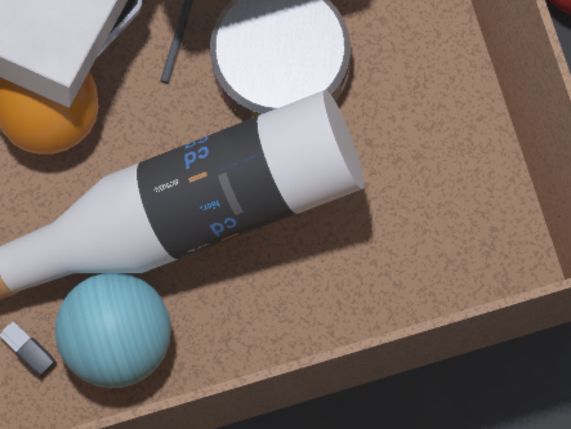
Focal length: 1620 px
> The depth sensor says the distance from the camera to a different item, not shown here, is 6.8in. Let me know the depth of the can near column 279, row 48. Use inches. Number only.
38.4
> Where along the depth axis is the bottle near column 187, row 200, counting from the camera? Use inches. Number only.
35.5
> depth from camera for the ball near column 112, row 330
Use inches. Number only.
35.8
